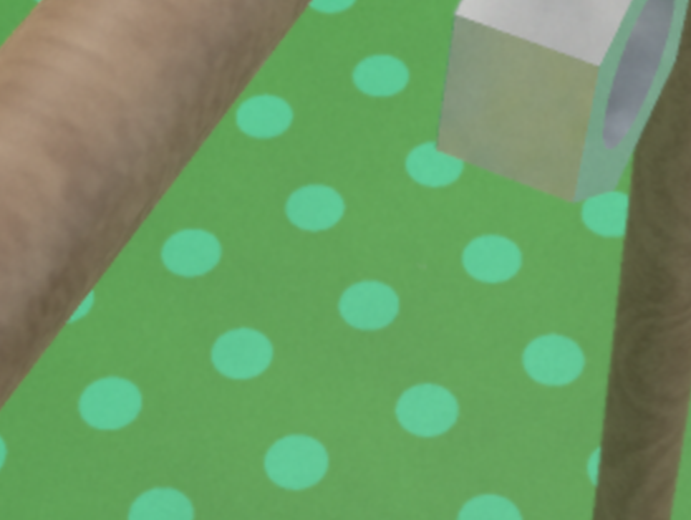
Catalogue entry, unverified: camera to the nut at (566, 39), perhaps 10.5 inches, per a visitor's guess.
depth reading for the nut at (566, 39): 9.2 inches
